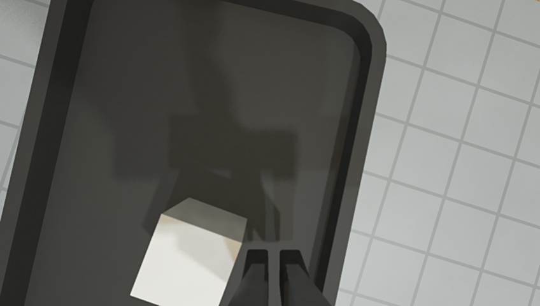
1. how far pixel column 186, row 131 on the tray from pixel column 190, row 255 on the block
Approx. 2.6 in.
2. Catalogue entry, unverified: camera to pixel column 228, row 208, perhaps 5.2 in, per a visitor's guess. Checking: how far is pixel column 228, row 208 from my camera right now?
Approx. 4.9 in.
